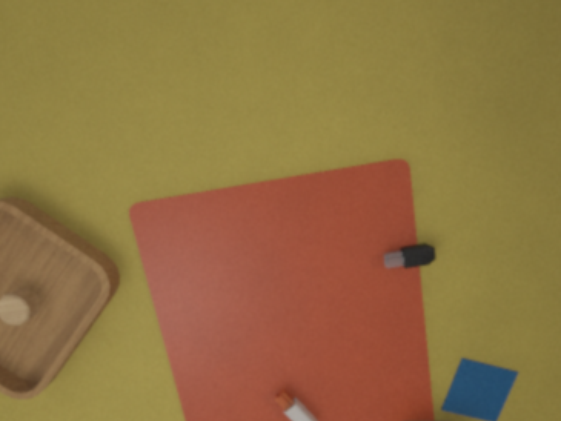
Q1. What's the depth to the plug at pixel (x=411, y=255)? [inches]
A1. 14.6 in

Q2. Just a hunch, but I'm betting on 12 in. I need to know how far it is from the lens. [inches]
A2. 14.6 in

